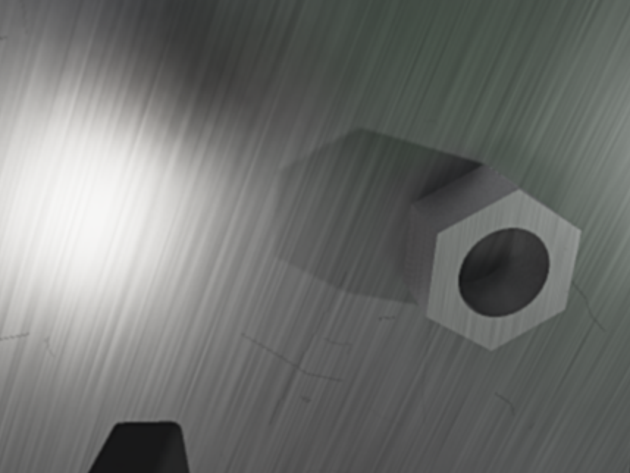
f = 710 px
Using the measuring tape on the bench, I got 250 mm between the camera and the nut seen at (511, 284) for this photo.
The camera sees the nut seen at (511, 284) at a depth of 250 mm.
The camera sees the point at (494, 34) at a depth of 226 mm.
